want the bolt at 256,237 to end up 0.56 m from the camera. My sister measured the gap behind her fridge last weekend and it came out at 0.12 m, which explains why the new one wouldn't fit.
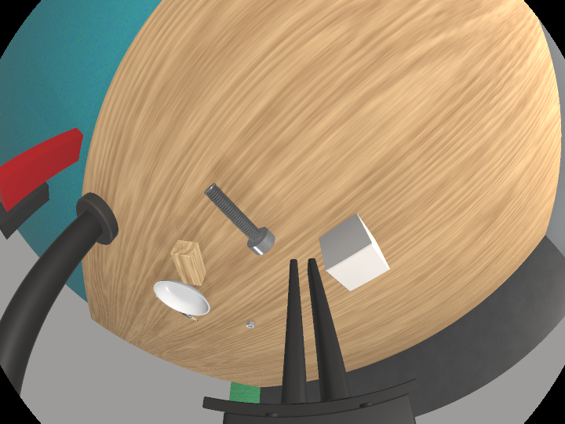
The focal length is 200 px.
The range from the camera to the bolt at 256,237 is 0.22 m.
